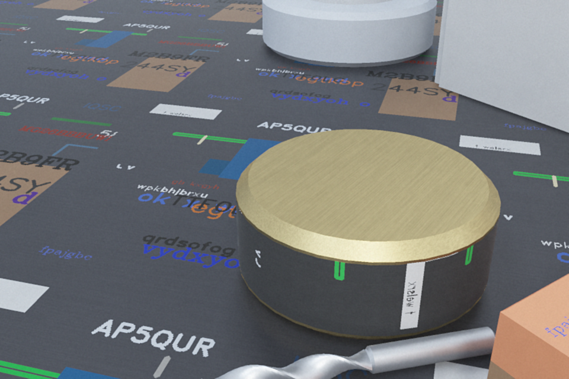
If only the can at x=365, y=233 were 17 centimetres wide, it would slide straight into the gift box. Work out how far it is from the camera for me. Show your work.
Actual size ≈ 7.9 cm
Edges: (236, 220), (493, 247)
Apparent size = √((493 − 236)² + (247 − 220)²) = 258 px
Focal length ≈ 650 px
Depth = focal length × actual size / apparent size = 650 × 7.9 / 258 = 19.9 cm
